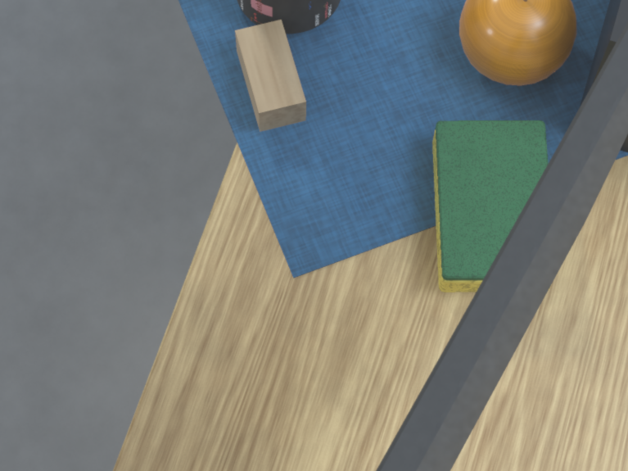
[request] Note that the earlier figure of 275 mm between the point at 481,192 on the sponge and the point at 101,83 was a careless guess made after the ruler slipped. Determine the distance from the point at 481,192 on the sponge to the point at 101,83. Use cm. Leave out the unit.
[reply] 107.7
